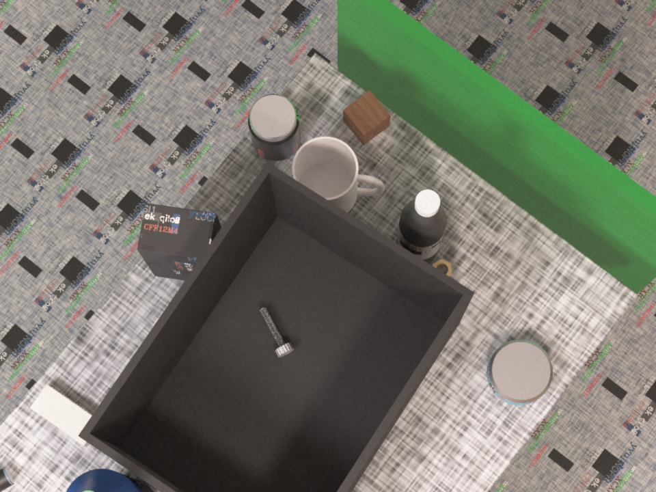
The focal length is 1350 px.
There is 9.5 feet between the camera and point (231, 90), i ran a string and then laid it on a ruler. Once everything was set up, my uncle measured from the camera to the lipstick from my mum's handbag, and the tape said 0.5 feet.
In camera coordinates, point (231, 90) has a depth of 9.5 feet.
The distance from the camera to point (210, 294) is 5.8 feet.
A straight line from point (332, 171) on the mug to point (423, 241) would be 0.7 feet long.
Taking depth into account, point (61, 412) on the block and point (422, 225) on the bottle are 1.8 feet apart.
